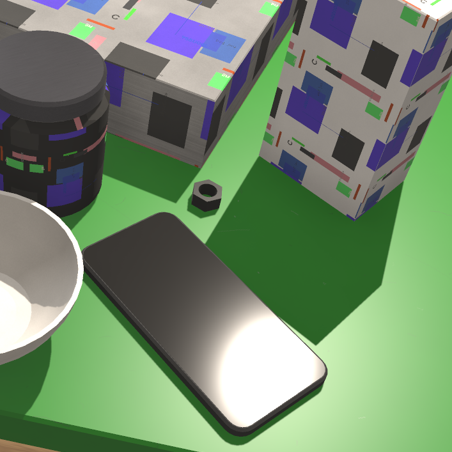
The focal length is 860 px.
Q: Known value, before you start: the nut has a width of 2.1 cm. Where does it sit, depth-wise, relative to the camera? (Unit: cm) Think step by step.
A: Physical span = 2.1 cm (from the question)
Edges: (192, 192), (220, 198)
Span in pixels = sqrt((220 - 192)^2 + (198 - 192)^2) = 29 px
Distance from the camera = focal length * physical span / span in pixels = 860 * 2.1 / 29 = 62.3 cm
